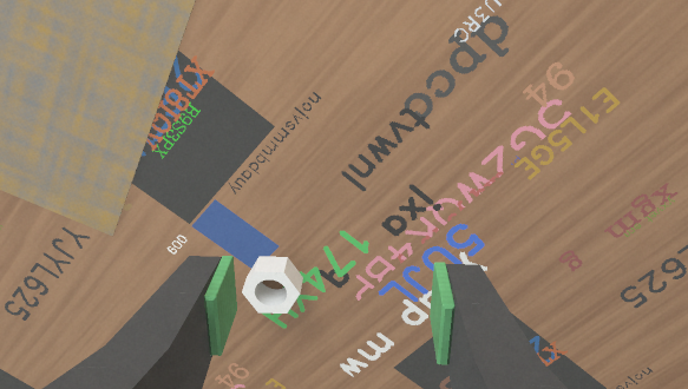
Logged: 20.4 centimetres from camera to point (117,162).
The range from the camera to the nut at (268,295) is 22.4 centimetres.
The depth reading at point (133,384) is 7 centimetres.
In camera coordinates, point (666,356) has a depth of 23.3 centimetres.
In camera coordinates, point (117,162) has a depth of 20.4 centimetres.
